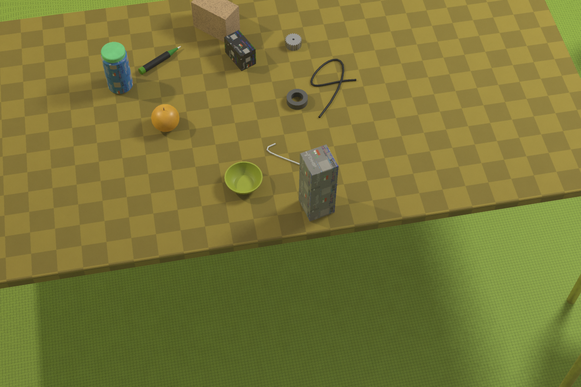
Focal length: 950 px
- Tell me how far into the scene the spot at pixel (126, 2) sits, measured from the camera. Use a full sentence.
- The depth at the spot at pixel (126, 2) is 3.73 m.
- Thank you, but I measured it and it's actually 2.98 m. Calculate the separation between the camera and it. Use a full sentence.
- The spot at pixel (126, 2) has a depth from the camera of 2.98 m.
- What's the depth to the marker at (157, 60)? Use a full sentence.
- The marker at (157, 60) is at a depth of 2.07 m.
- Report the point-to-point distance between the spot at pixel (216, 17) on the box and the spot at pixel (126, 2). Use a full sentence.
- The vector from the spot at pixel (216, 17) on the box to the spot at pixel (126, 2) has a length of 1.01 m.
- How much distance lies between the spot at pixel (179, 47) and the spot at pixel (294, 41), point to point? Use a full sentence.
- The vector from the spot at pixel (179, 47) to the spot at pixel (294, 41) has a length of 0.25 m.
